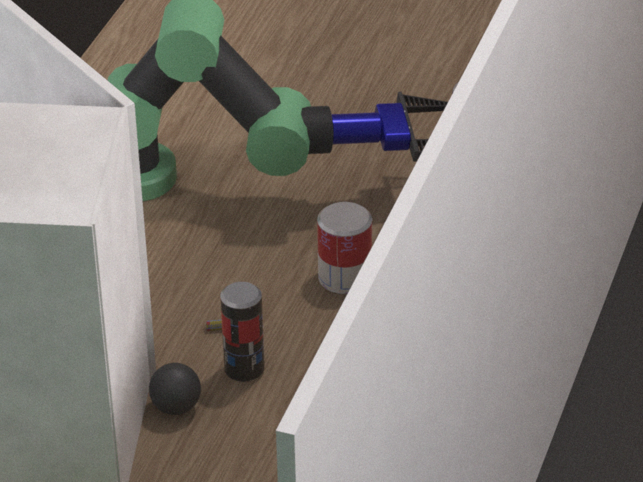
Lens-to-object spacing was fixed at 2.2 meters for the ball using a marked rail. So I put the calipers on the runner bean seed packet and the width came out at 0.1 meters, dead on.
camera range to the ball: 2.2 meters
